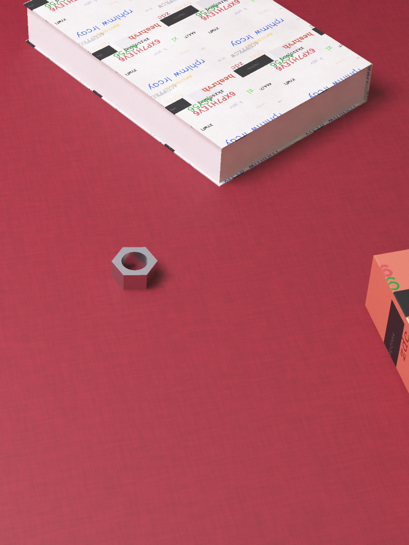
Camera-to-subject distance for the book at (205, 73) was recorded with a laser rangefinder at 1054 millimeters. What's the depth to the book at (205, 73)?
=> 1054 millimeters.
